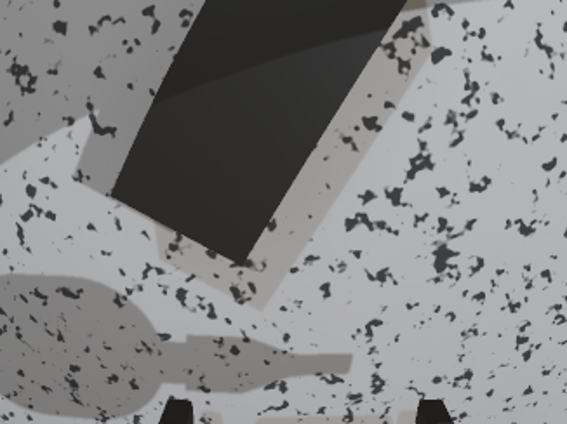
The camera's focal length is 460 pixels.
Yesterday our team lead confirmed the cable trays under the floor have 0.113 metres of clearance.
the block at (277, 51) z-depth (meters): 0.113
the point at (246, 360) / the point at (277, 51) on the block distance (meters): 0.134
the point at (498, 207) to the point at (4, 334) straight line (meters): 0.234
